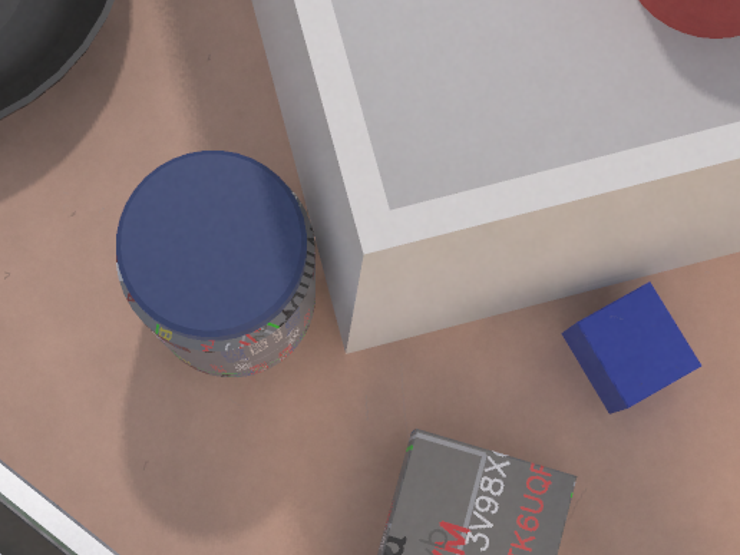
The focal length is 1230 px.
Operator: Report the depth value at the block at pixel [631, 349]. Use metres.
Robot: 0.509
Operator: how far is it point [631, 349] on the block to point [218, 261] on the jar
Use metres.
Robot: 0.185
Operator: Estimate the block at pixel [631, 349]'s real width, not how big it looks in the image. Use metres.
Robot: 0.042
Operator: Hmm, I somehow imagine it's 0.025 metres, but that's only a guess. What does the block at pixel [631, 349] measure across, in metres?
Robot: 0.042
